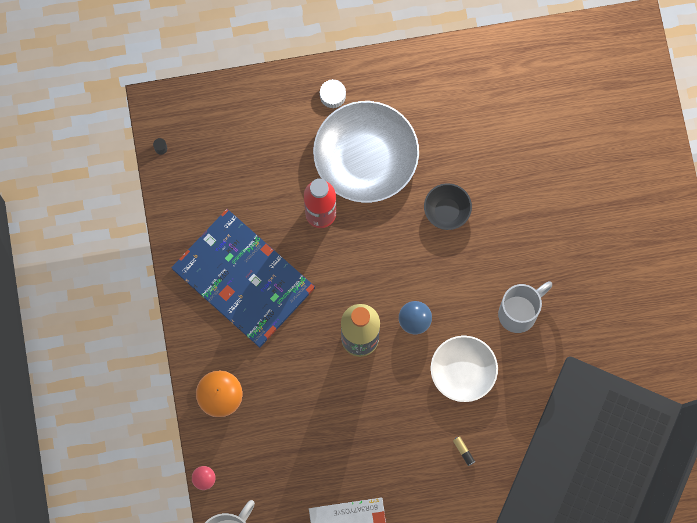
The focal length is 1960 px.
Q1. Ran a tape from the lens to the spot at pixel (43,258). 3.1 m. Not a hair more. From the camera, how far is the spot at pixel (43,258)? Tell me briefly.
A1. 3.1 m, going by the figure you gave.

